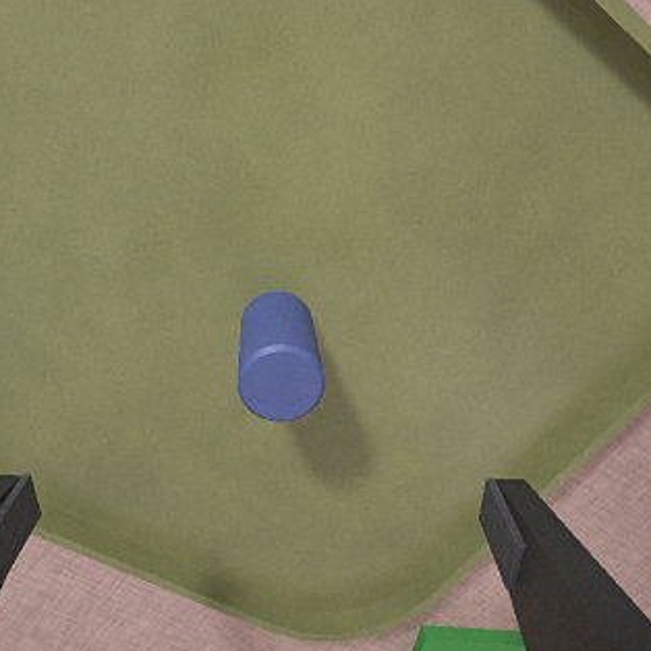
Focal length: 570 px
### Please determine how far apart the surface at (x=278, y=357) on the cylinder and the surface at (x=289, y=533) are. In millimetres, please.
122

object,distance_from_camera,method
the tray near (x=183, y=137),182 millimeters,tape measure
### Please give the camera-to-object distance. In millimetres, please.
182

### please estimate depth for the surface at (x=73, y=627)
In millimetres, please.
268

